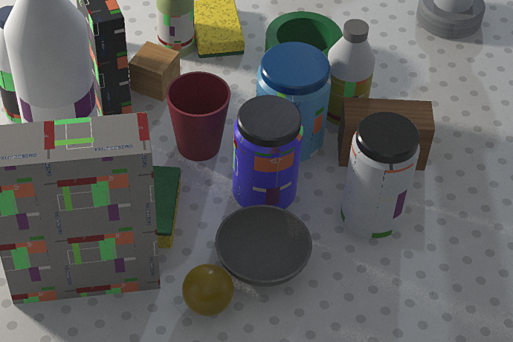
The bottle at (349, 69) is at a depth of 1.14 metres.
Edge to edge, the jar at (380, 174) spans 0.07 metres.
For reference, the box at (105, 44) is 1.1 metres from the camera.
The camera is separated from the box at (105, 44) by 1.1 metres.
